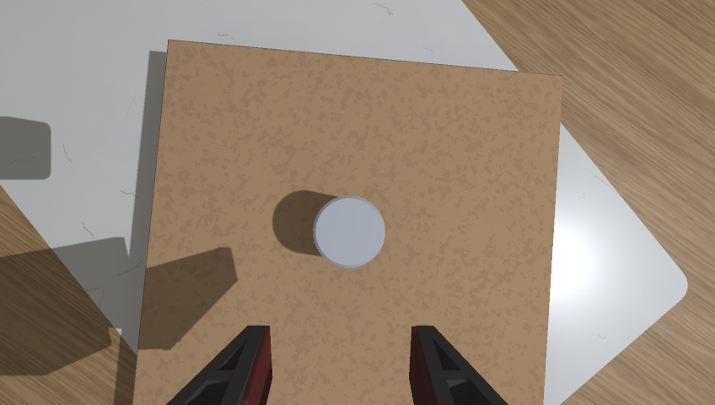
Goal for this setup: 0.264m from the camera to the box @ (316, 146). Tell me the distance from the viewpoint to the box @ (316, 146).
0.254m
